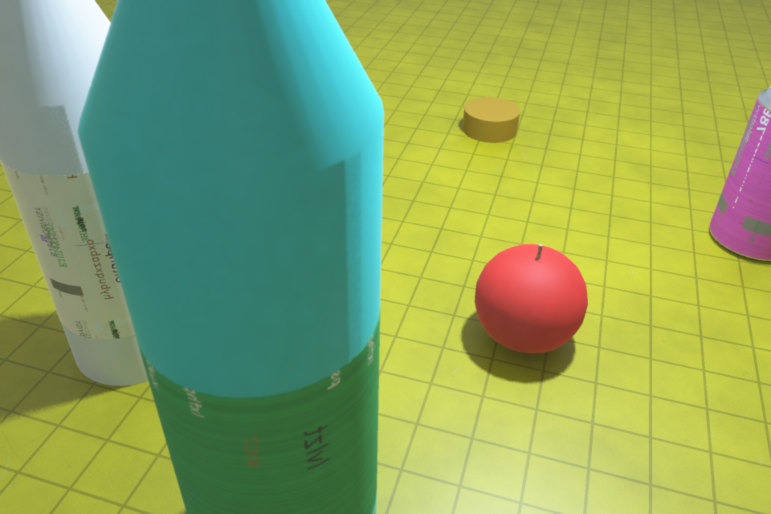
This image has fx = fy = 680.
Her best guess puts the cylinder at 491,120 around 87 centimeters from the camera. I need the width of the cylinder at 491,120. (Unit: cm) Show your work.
Distance from the camera ≈ 67.2 cm
Edge pixels: (464, 116), (517, 123)
Apparent size = √((517 - 464)² + (123 - 116)²) = 53 px
Real size = distance from the camera · apparent size / focal length = 67.2 · 53 / 680 = 5.2 cm
